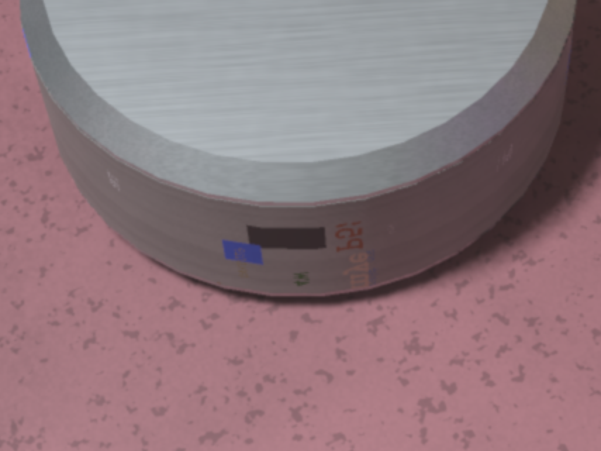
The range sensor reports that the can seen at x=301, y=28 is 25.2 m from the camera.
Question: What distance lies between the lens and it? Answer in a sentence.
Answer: About 25.2 cm, going by the photo. Is 25.2 m a typo?

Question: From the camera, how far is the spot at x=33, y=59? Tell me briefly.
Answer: Somewhere near 25.7 cm.

